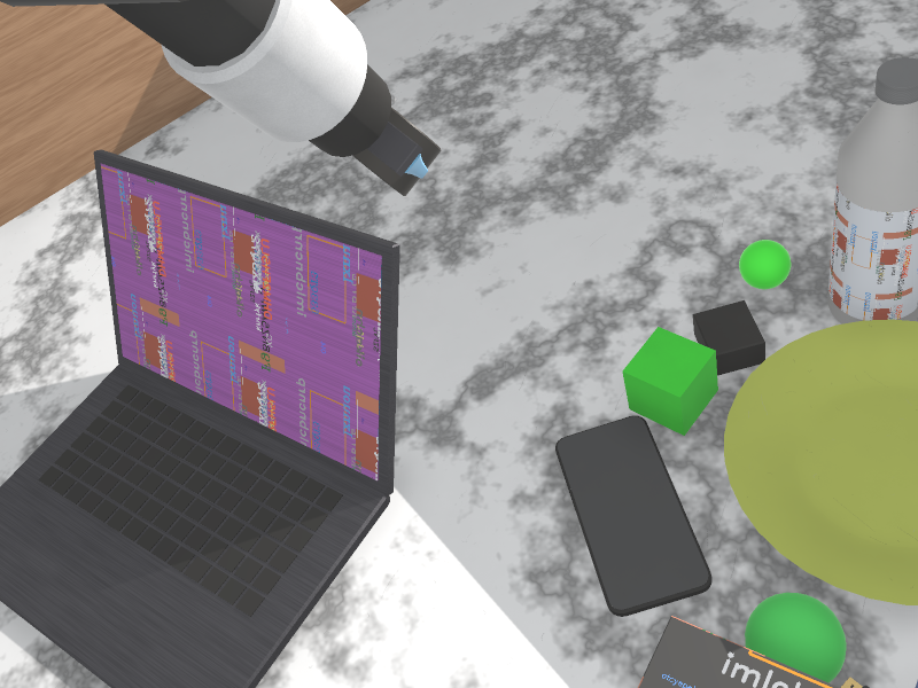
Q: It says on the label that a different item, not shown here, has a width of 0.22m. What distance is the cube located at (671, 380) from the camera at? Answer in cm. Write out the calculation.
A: True size: about 6.8 cm
Edges: (631, 360), (711, 398)
Size in the image = sqrt((711 - 631)^2 + (398 - 360)^2) = 89 px
Focal length: about 950 px
Depth = focal length * true size / size in the image = 950 * 6.8 / 89 = 72.6 cm
